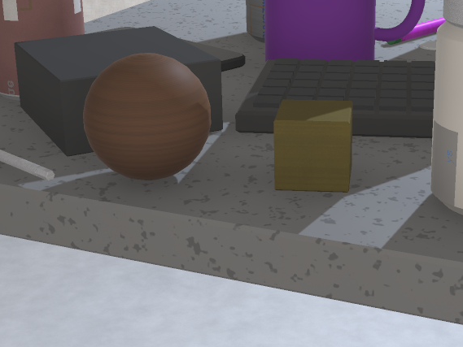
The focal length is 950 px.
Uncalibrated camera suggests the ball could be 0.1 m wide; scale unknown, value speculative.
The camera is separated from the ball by 0.468 m.
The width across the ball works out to 0.064 m.
